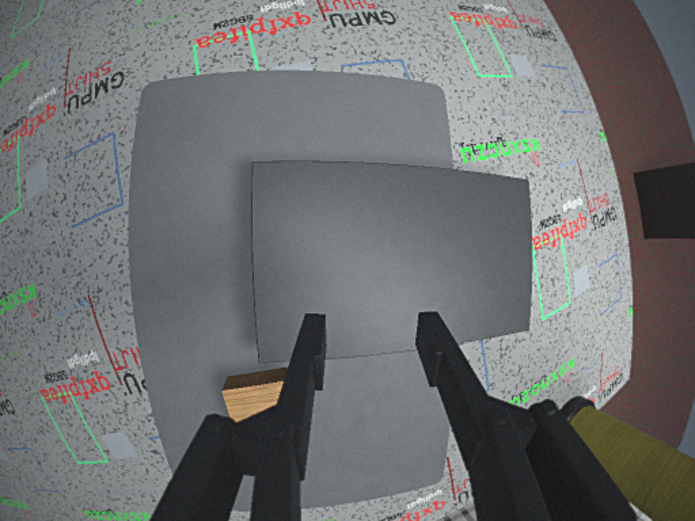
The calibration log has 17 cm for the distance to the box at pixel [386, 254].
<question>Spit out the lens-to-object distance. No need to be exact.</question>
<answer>17 cm.</answer>
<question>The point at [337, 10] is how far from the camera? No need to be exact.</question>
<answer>Depth: 18 cm.</answer>
